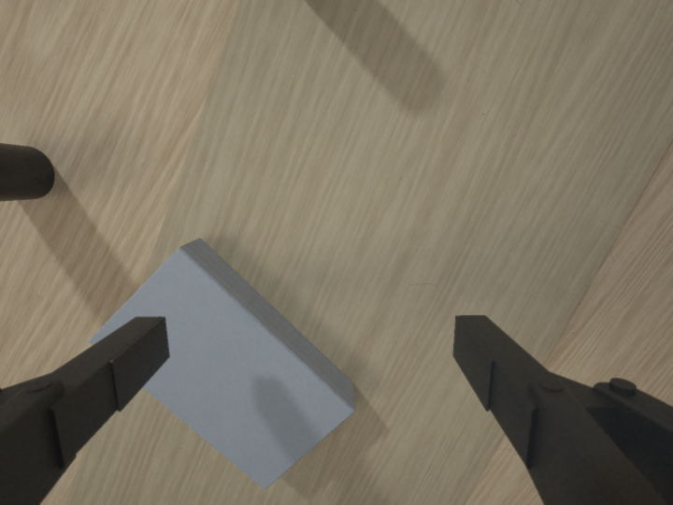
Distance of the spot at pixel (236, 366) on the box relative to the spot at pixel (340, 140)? 11.8 centimeters
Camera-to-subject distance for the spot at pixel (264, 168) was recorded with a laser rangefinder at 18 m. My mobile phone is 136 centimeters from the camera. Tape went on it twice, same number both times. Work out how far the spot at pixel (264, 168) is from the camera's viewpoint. That 18 m doesn't fit this picture. I'd estimate 18.4 centimeters.
